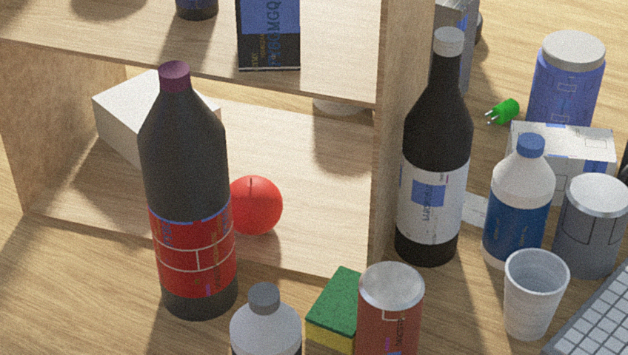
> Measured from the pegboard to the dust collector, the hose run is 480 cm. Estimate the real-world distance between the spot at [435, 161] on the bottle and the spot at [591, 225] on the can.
Looks like 19.3 cm.
